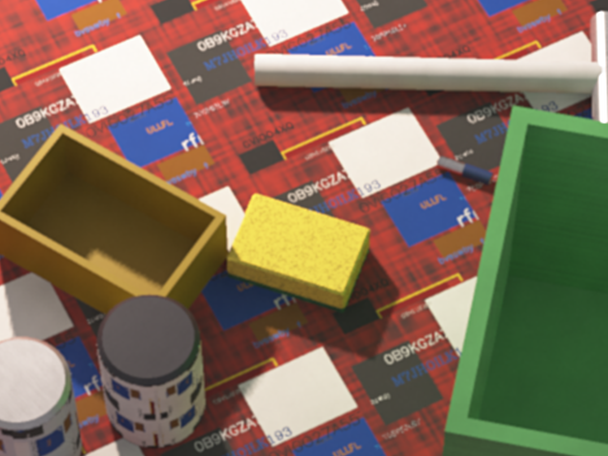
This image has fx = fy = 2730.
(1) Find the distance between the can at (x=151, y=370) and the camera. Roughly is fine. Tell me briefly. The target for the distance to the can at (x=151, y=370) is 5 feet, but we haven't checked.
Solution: The can at (x=151, y=370) sits about 6 feet away.
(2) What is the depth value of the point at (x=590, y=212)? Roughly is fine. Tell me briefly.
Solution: Its depth is about 7 feet.
